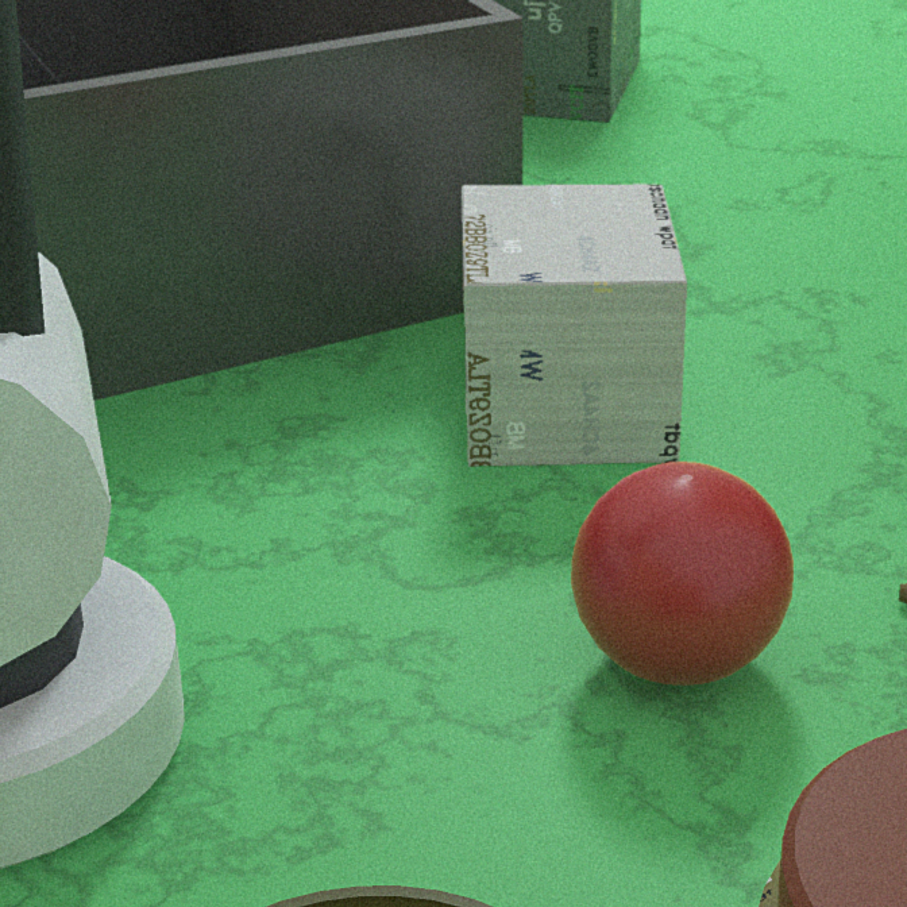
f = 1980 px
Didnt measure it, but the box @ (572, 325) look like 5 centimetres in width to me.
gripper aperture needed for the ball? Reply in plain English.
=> Probably around 6.5 centimetres.
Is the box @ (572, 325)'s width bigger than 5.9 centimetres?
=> yes
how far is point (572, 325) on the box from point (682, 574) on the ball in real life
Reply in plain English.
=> approx 15.1 centimetres
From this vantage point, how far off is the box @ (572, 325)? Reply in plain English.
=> I'd estimate 68.1 centimetres.
